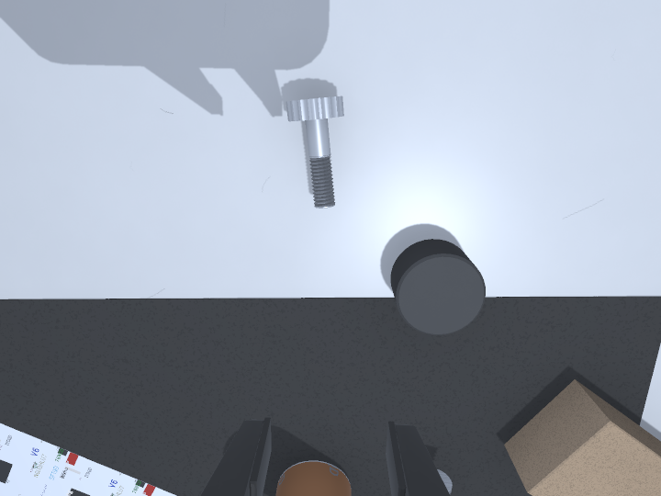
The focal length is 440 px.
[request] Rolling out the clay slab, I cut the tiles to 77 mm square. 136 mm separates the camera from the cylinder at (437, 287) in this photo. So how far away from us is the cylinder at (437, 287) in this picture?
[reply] Using the given value, 136 mm.
